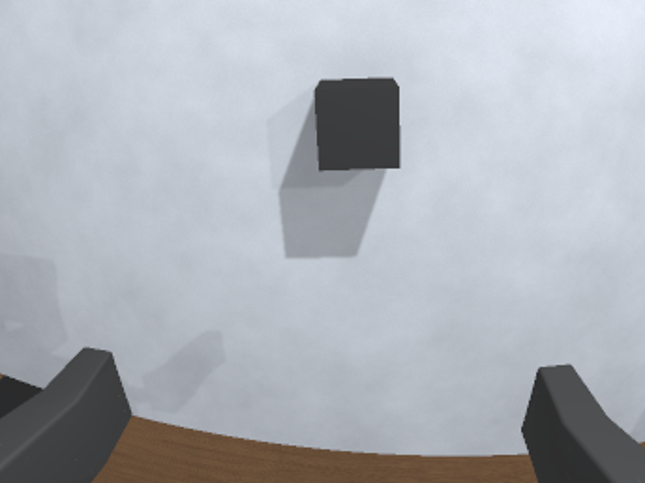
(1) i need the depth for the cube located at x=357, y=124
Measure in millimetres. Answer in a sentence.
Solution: The z-distance from the camera to the cube located at x=357, y=124 is 200 mm.
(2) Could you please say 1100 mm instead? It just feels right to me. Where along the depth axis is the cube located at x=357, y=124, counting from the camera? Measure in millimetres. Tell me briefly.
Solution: The depth of the cube located at x=357, y=124 is 200 mm.
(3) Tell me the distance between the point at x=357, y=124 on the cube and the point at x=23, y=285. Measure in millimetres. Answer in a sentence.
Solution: Between the point at x=357, y=124 on the cube and the point at x=23, y=285, the distance is 260 mm.
